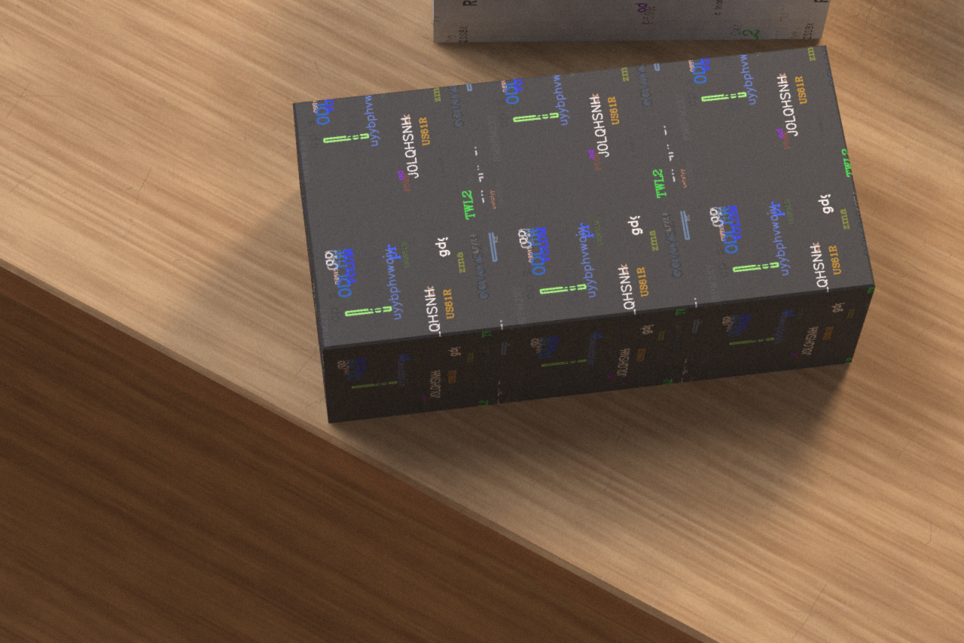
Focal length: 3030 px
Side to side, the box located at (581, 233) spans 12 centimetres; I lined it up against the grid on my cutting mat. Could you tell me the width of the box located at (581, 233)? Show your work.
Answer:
Real size ≈ 12.0 cm (given)
So the width is 12.0 cm.
